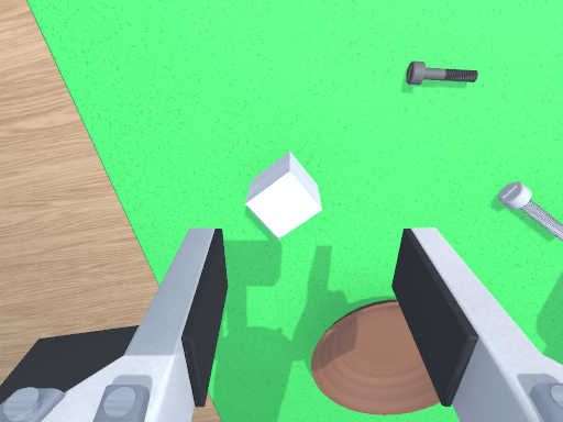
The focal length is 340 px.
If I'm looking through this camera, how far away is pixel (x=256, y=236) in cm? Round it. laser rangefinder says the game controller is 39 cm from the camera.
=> The distance from the camera to pixel (x=256, y=236) is 23 cm.
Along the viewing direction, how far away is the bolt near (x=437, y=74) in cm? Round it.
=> The distance from the camera to the bolt near (x=437, y=74) is 17 cm.
